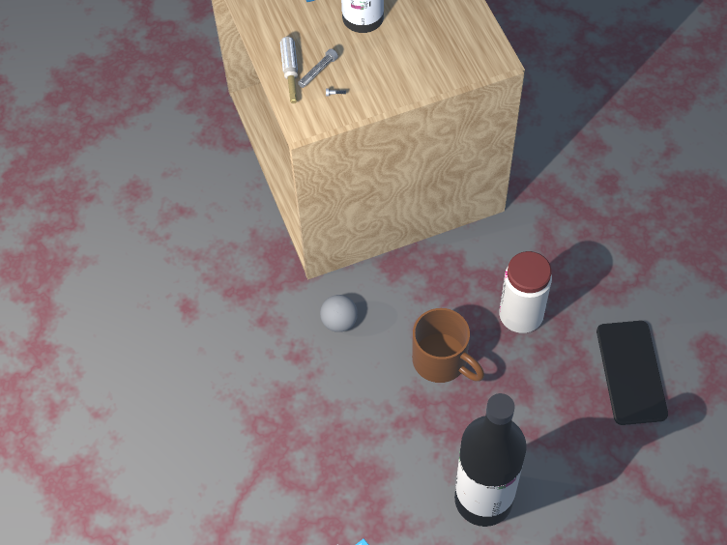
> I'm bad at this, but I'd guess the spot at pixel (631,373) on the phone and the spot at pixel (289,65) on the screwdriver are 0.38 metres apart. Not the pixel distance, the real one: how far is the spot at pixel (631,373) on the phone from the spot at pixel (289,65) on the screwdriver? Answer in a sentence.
They're about 0.62 metres apart.
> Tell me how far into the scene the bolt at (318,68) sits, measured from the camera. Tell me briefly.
Estimated at 1.55 metres.
